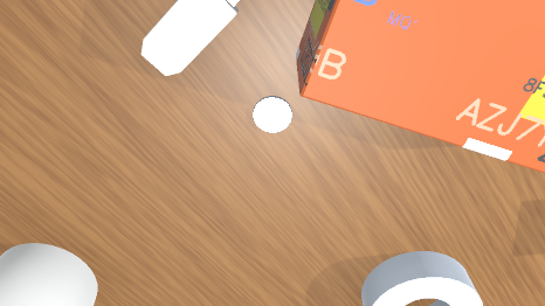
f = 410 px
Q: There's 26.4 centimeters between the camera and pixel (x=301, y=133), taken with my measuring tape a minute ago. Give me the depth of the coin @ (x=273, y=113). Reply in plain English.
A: Depth: 25.4 centimeters.
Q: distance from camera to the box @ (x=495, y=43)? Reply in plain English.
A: The camera is 16.7 centimeters from the box @ (x=495, y=43).
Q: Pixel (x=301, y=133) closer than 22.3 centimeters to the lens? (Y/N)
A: N.
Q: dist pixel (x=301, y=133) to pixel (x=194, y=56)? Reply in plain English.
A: Straight line: 8.2 centimeters.
